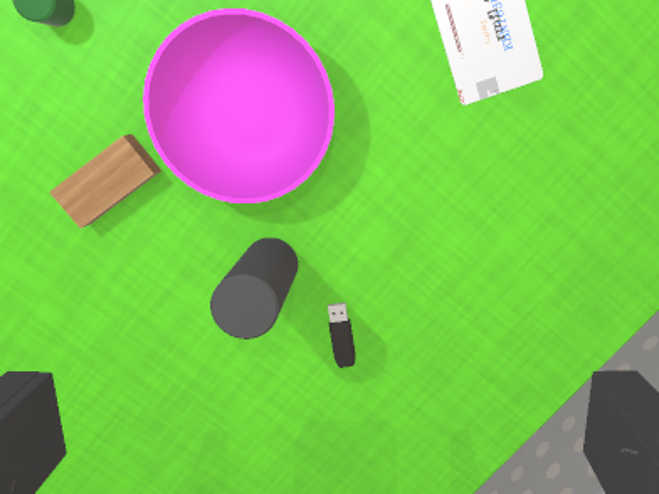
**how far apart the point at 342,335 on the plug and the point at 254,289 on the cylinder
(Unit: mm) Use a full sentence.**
The straight-line distance between the point at 342,335 on the plug and the point at 254,289 on the cylinder is 109 millimetres.

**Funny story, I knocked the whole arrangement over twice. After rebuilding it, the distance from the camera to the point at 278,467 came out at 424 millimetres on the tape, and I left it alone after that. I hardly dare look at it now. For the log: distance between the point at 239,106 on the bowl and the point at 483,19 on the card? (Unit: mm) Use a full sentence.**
Going straight from the point at 239,106 on the bowl to the point at 483,19 on the card covers 149 millimetres.

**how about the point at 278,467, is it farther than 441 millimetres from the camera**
no

